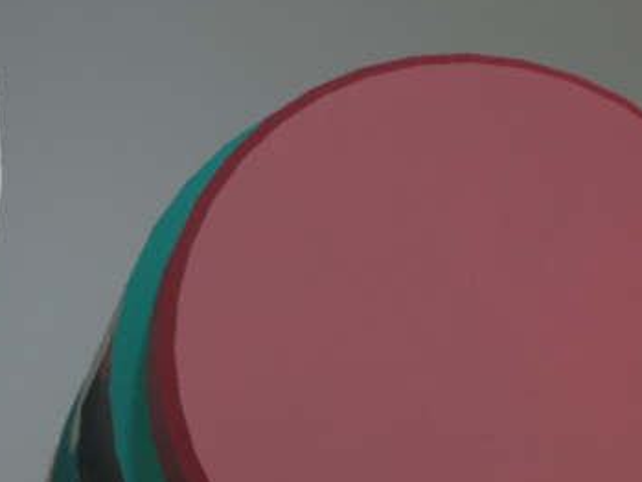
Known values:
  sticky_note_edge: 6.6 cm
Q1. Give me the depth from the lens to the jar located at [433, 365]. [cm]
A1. 58.1

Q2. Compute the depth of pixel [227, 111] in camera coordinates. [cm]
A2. 69.3

